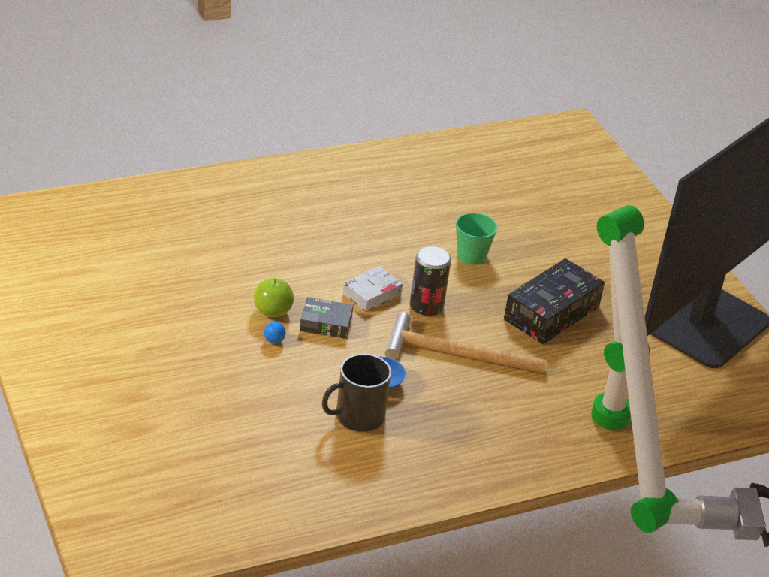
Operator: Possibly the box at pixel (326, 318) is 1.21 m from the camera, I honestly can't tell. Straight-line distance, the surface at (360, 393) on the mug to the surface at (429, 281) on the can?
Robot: 0.35 m
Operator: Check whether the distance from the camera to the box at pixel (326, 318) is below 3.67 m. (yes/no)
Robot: Yes
